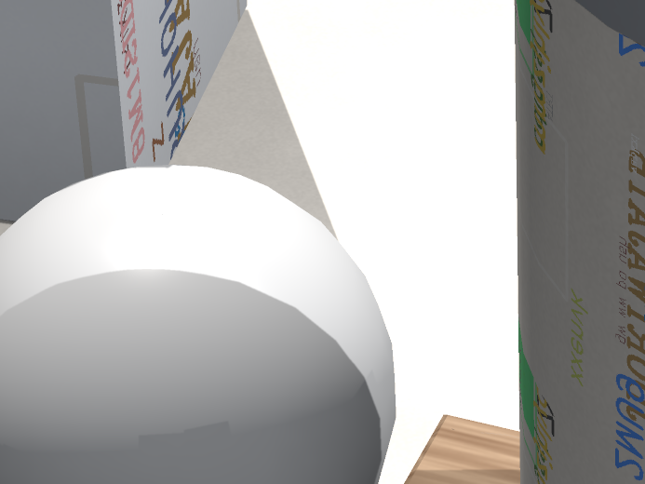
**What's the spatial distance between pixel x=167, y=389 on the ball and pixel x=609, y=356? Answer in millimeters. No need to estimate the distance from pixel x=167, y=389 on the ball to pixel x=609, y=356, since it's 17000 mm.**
I think there's been a mix-up: it looks like 99 mm, not 17000 mm.

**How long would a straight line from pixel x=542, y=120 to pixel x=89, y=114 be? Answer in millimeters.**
The distance is about 200 mm.

